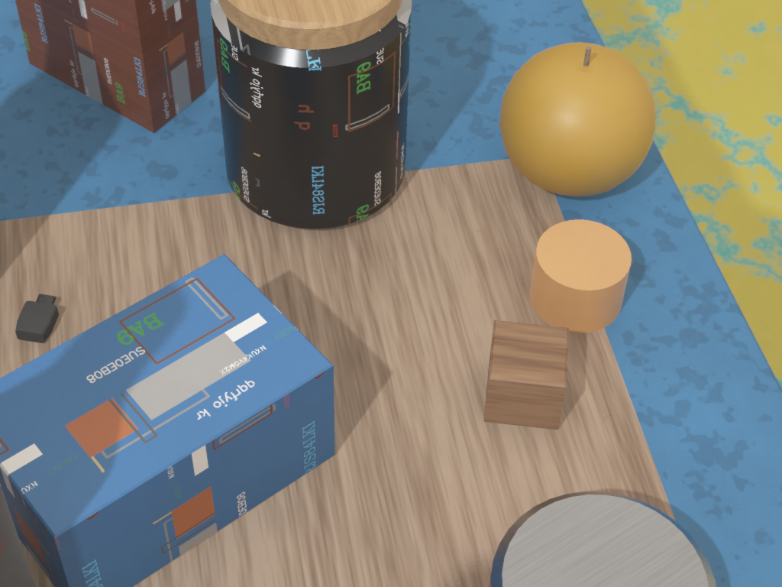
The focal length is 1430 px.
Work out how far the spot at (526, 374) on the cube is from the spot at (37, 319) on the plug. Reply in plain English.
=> Roughly 221 mm in a straight line.
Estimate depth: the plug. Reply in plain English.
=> Somewhere near 642 mm.
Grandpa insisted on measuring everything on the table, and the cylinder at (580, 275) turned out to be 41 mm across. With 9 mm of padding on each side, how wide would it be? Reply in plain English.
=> That comes to 59 mm.
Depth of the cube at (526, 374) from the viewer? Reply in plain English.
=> That's 590 mm.
